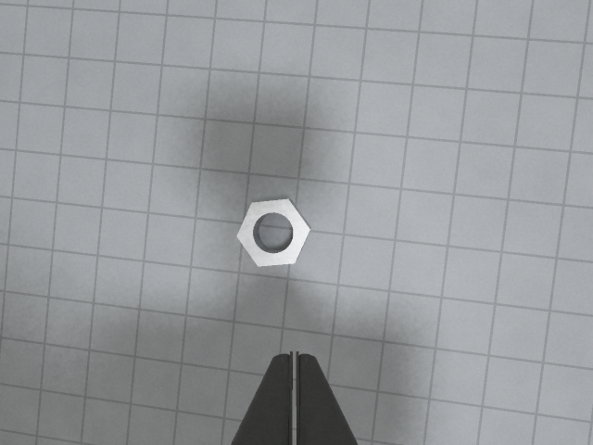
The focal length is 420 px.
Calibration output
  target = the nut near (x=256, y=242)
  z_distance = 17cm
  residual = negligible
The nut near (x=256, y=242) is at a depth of 17cm.
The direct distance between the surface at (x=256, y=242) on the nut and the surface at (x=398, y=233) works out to 6cm.
